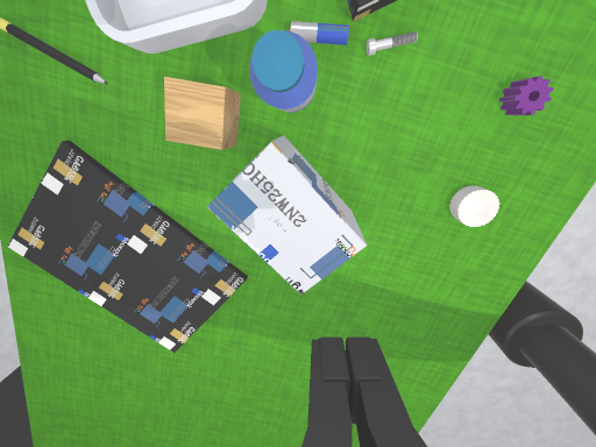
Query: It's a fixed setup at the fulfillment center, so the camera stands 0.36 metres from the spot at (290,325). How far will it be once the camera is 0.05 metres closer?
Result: 0.31 metres
